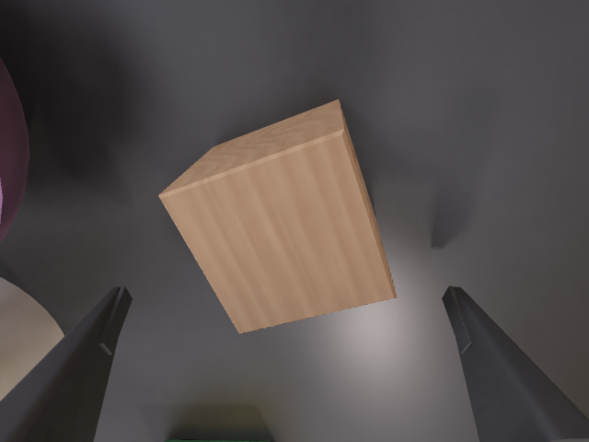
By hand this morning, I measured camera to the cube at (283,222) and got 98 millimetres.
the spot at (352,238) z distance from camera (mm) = 98
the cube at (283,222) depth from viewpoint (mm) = 98
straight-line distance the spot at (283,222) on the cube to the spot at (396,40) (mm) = 80
